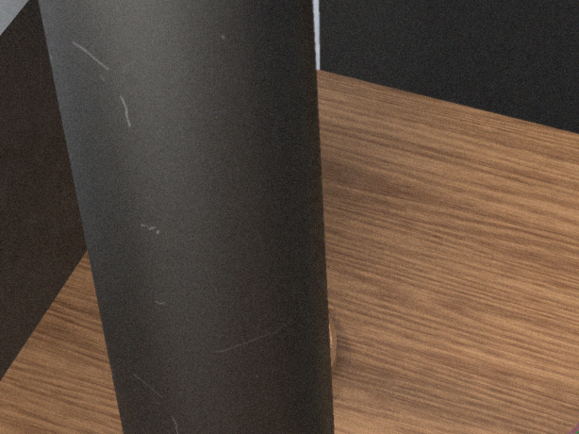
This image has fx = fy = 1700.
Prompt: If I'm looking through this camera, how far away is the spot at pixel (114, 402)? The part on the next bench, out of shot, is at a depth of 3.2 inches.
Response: 40.7 inches

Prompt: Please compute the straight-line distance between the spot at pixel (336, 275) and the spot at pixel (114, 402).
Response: 6.7 inches

